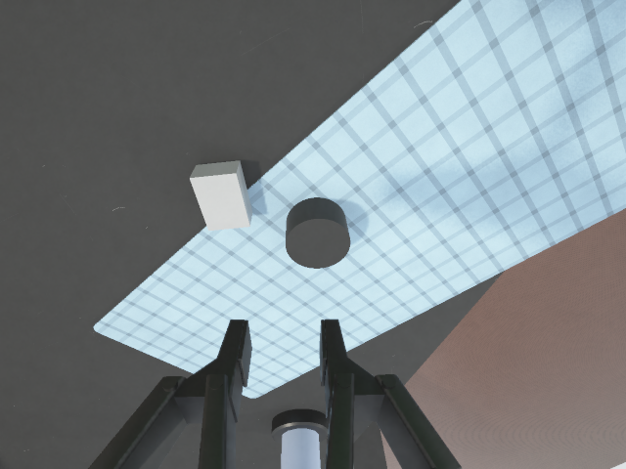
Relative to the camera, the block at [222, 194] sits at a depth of 23.9 centimetres.
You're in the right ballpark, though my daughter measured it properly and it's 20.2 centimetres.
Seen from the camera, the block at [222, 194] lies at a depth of 20.2 centimetres.
